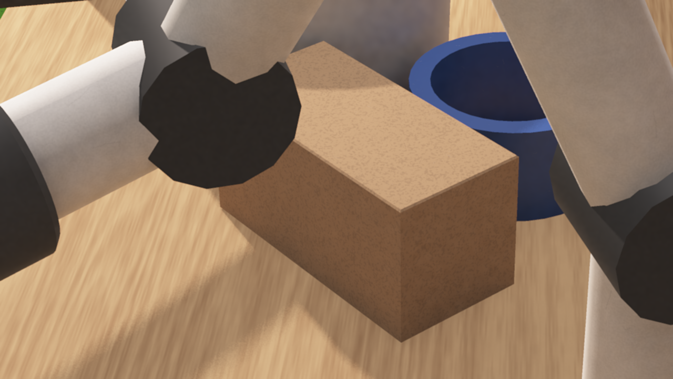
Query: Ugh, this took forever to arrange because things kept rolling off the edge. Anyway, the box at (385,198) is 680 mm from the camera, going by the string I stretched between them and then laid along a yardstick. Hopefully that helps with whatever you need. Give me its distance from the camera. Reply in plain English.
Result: I'll go with the given 680 mm.
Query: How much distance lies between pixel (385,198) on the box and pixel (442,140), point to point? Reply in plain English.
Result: 50 mm
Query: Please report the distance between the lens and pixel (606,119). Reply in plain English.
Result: It's 502 mm away.
